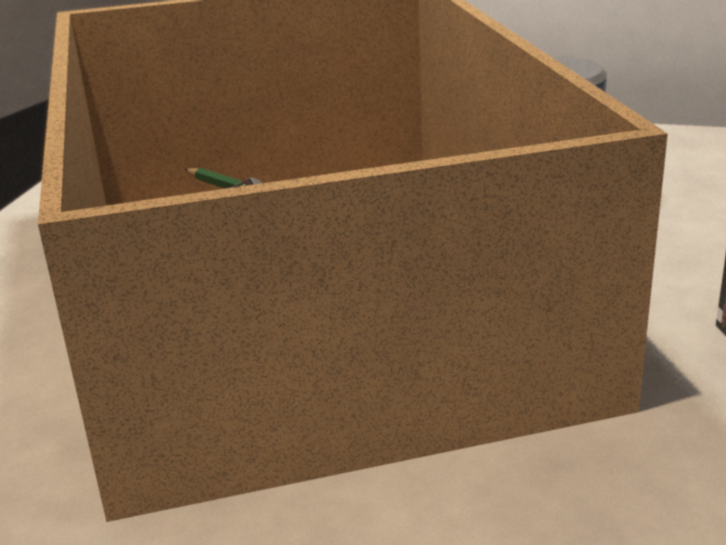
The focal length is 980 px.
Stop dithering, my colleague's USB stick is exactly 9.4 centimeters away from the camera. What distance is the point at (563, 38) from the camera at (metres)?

1.066

